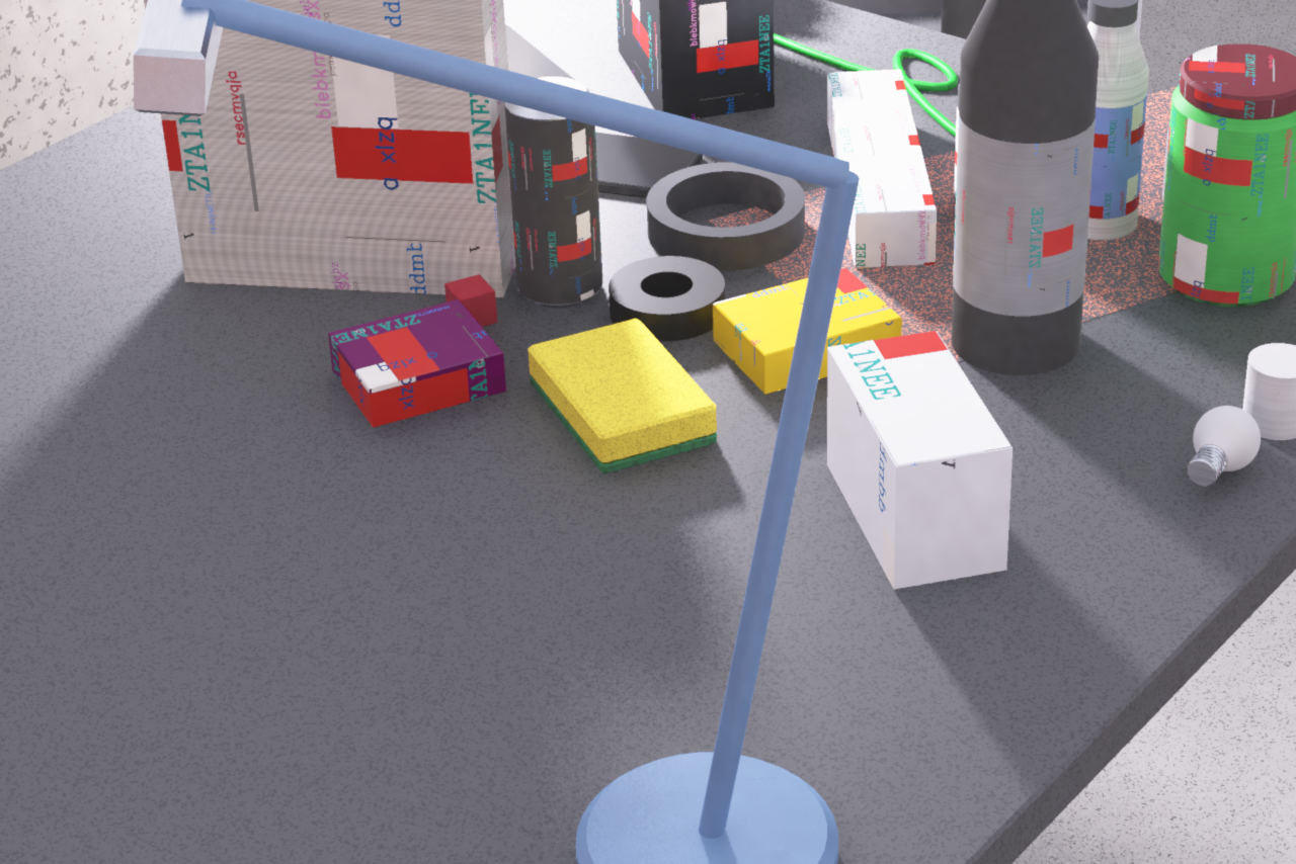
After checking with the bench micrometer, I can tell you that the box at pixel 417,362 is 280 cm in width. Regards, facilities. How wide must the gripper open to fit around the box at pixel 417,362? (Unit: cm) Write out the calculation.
280 cm can't be right, so I'll go by the picture.
Depth: about 153.7 cm
Edge pixels: (342, 382), (493, 341)
Size in pixels = sqrt((493 - 342)^2 + (382 - 341)^2) = 156 px
Focal length: about 2650 px
Actual size = depth * size in pixels / focal length = 153.7 * 156 / 2650 = 9.0 cm
